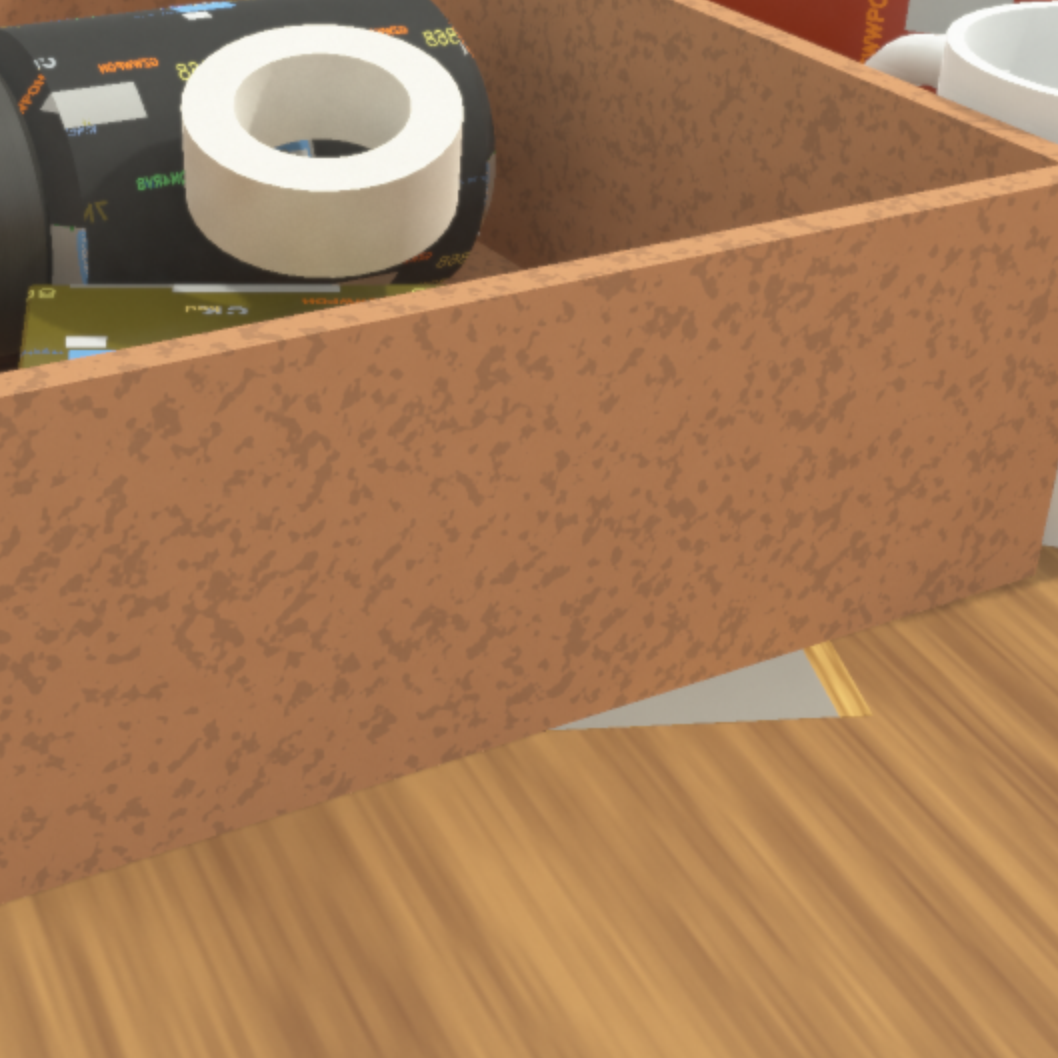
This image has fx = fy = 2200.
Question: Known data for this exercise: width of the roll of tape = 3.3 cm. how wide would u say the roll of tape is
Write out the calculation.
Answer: True size: about 3.3 cm (your figure)
So the width is 3.3 cm.
